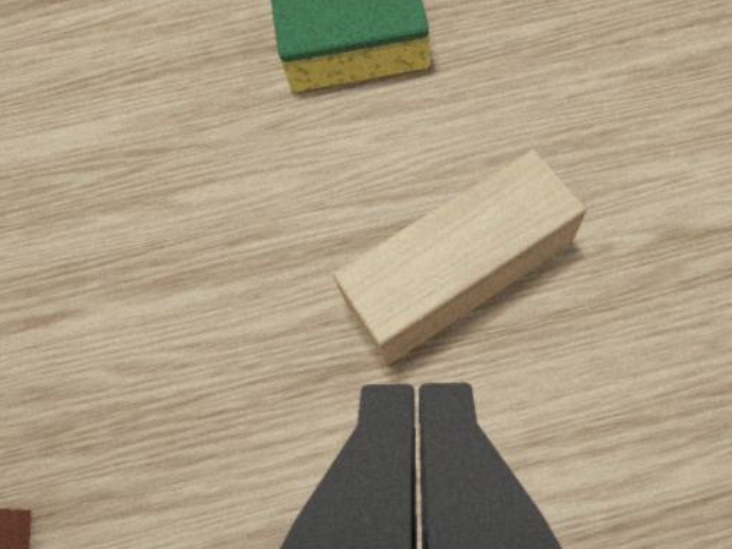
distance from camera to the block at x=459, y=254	24 centimetres
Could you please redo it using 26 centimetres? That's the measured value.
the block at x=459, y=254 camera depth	26 centimetres
